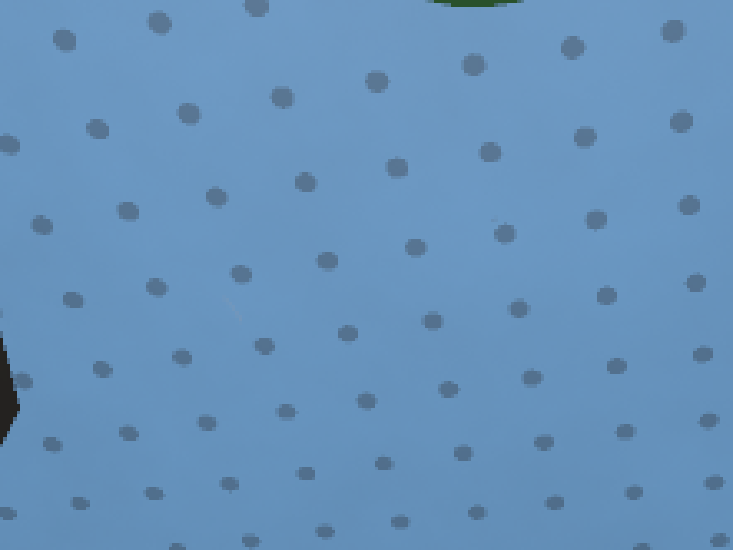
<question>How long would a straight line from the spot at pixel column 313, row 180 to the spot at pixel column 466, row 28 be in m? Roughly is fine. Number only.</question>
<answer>0.08</answer>
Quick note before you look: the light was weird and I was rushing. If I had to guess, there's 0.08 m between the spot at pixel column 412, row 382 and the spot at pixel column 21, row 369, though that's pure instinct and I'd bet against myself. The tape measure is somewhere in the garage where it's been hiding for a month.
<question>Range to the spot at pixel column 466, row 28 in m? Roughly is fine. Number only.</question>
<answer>0.35</answer>
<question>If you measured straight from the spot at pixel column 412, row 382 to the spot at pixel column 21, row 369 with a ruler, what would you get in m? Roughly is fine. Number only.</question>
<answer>0.15</answer>
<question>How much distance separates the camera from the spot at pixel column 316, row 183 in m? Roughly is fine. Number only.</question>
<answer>0.38</answer>
